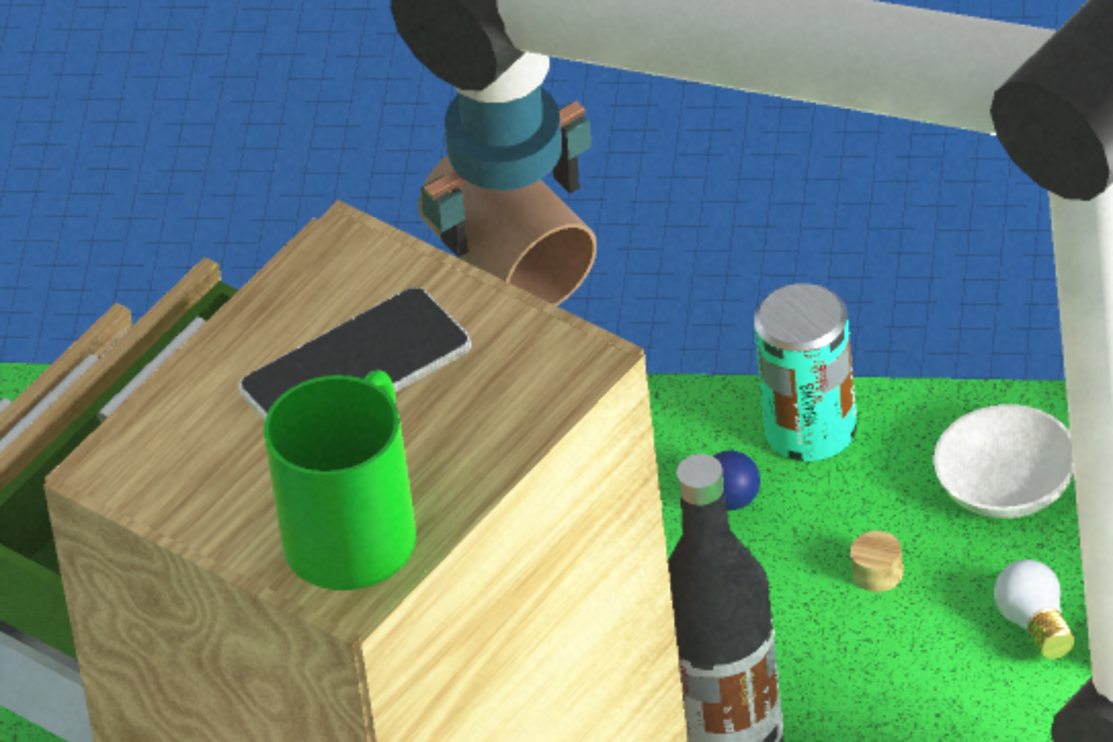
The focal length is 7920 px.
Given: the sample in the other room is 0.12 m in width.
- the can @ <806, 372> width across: 0.07 m.
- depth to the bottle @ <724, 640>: 5.28 m.
